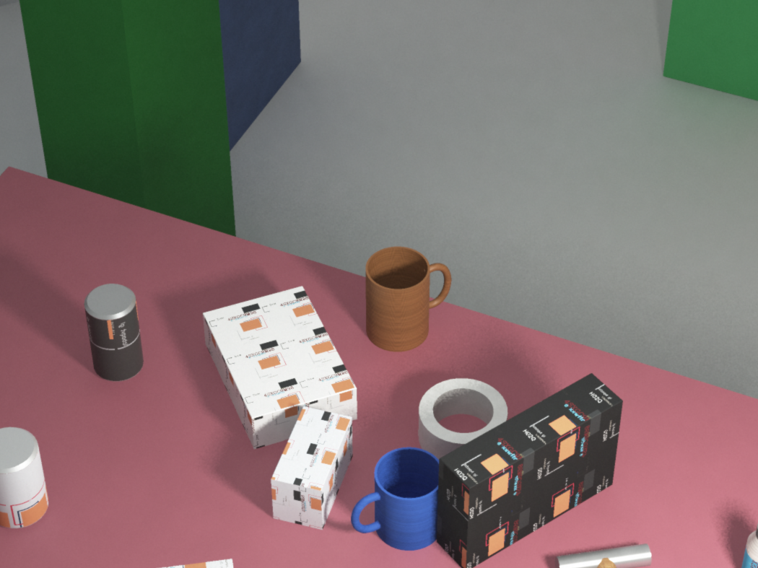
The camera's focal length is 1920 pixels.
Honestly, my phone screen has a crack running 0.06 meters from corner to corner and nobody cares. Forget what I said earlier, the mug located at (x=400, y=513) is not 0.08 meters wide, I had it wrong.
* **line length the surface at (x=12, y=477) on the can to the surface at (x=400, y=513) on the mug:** 0.46 meters
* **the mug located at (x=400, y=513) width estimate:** 0.09 meters
